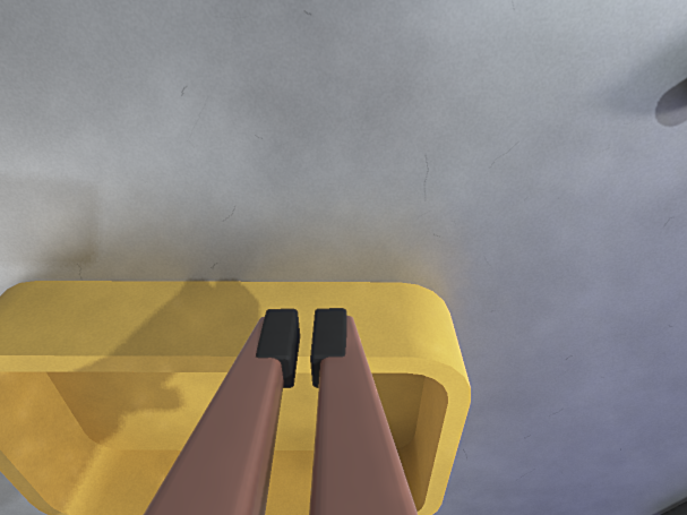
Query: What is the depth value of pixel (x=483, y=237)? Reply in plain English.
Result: Pixel (x=483, y=237) is at a depth of 5.7 inches.
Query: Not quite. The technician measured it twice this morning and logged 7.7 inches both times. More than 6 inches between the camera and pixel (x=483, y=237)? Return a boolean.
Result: true
